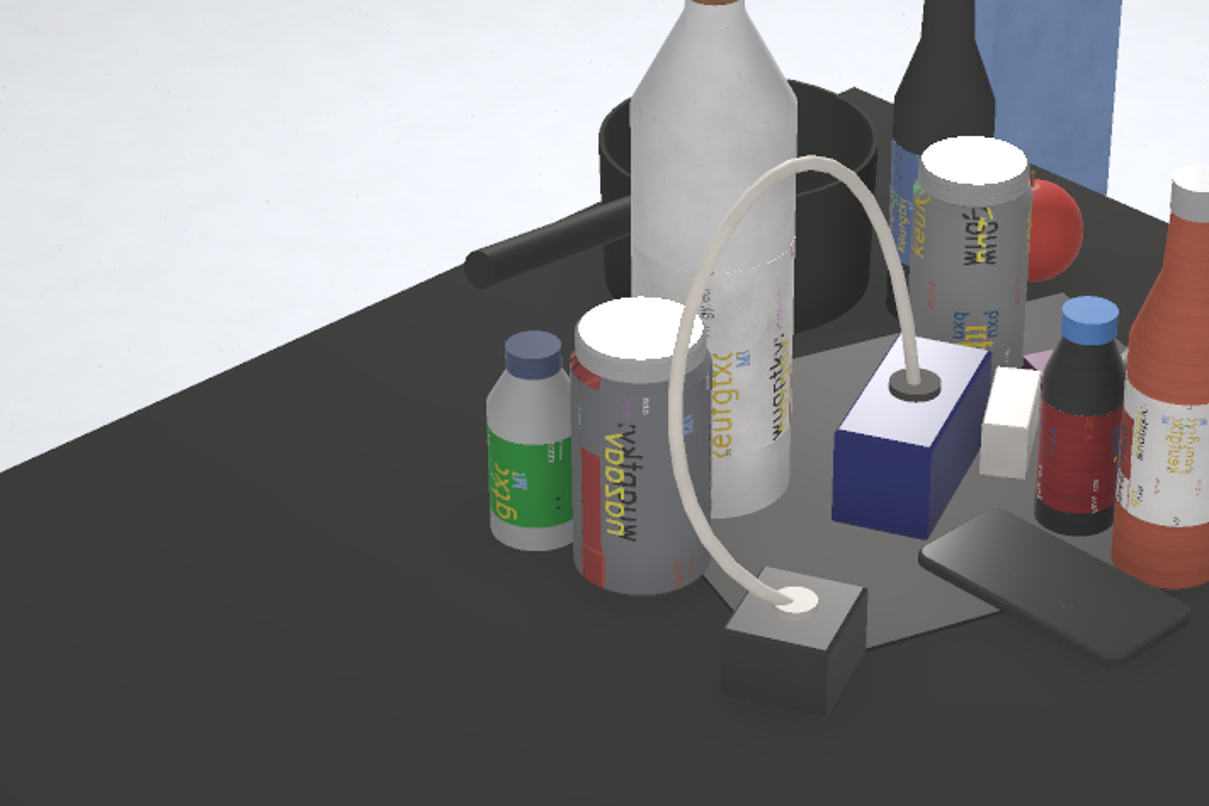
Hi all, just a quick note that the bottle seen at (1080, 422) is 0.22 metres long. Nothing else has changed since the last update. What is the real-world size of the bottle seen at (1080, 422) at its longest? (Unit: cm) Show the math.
Actual size = 22.0 cm (your figure)
So the length is 22.0 cm.
